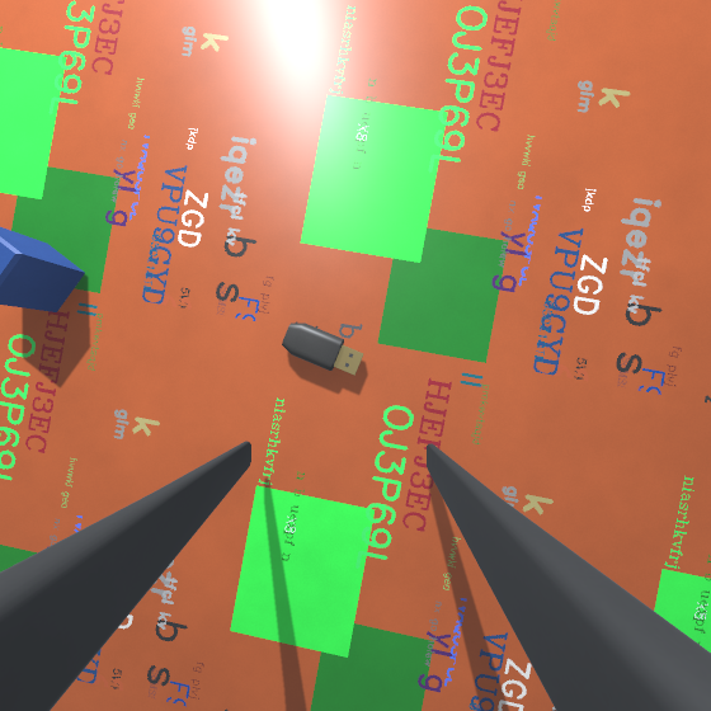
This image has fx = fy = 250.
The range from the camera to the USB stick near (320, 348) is 12.3 centimeters.
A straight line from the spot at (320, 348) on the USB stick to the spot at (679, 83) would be 22.8 centimeters long.
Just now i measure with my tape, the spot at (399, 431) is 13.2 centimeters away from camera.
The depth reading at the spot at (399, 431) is 13.2 centimeters.
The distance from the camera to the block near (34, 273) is 12 centimeters.
